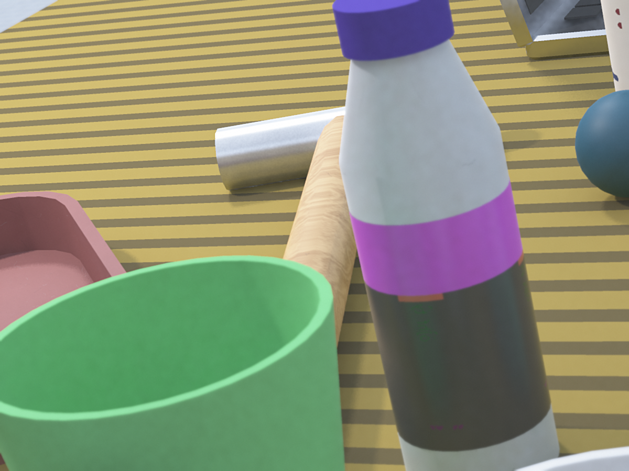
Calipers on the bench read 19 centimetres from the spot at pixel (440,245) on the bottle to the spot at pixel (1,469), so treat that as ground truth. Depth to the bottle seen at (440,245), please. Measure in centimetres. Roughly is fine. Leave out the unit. 51
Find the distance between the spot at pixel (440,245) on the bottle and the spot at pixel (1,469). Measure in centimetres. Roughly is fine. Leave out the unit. 19
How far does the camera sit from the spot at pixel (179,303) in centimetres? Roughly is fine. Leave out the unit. 49
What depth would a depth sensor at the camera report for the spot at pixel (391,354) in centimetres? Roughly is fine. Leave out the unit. 53
